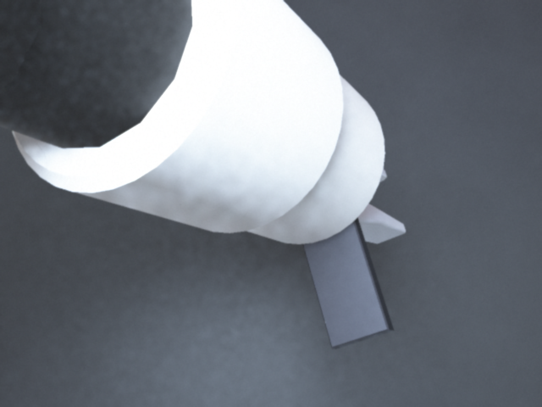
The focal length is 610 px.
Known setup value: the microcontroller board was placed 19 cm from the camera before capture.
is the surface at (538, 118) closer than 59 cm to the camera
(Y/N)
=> Y
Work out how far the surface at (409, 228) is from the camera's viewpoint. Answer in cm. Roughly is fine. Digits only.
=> 43
